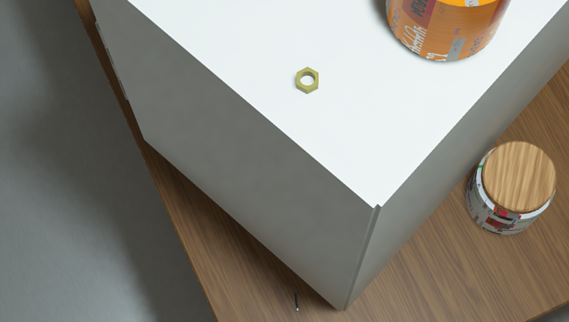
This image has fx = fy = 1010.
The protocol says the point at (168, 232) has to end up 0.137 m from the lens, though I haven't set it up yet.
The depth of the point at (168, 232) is 1.778 m.
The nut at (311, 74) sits 0.731 m from the camera.
